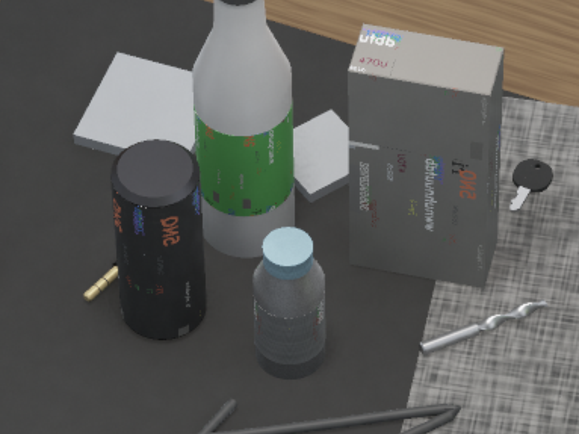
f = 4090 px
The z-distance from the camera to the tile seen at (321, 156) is 2.59 m.
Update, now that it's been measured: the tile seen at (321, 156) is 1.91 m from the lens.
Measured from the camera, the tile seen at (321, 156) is 1.91 m away.
